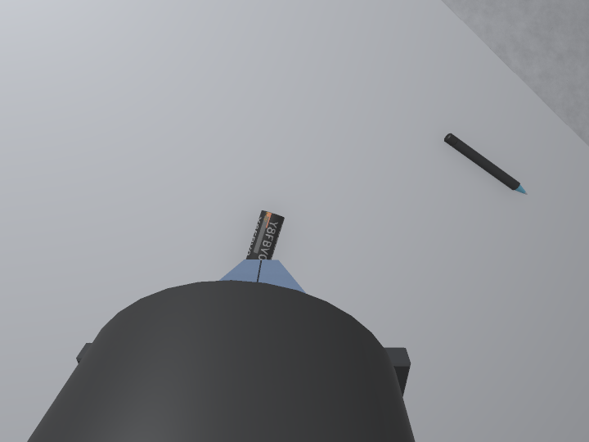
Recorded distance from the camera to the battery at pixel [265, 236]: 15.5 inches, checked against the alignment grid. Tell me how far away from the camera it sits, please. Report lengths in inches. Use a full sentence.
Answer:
Along the camera's viewing axis, the battery at pixel [265, 236] is 15.5 inches out.
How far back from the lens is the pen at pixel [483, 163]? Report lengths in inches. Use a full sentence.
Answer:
In camera coordinates, the pen at pixel [483, 163] has a depth of 17.8 inches.
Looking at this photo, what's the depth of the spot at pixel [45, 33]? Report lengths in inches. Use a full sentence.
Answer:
The distance between the lens and the spot at pixel [45, 33] is 15.3 inches.
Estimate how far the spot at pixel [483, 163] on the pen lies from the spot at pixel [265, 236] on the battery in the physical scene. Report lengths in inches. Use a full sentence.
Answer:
Going straight from the spot at pixel [265, 236] on the battery to the spot at pixel [483, 163] on the pen covers 11.6 inches.
